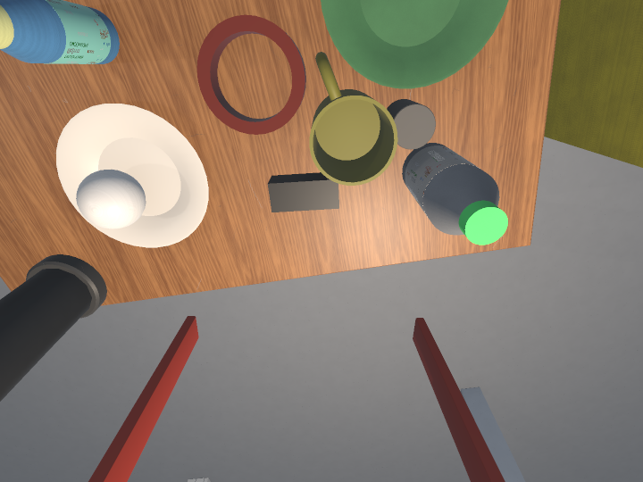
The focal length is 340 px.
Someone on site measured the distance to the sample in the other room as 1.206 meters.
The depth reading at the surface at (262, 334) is 1.595 meters.
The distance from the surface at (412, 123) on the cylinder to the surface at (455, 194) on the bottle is 0.084 meters.
